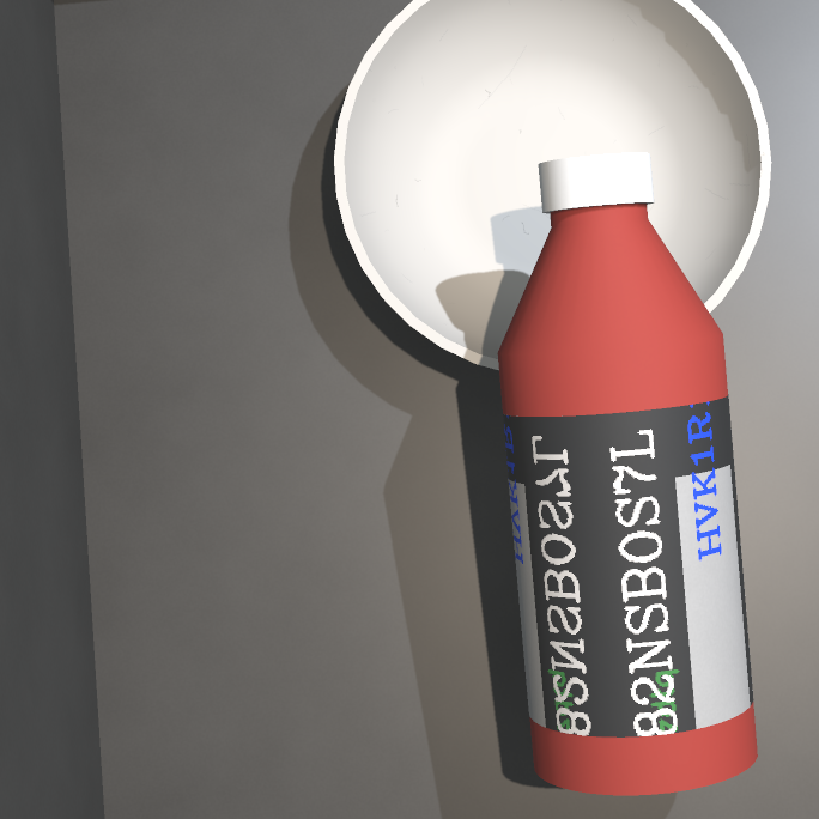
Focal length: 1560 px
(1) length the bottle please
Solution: Approximately 16.3 centimeters.
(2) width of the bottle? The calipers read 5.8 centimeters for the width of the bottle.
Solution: According to the information above, 5.8 centimeters.
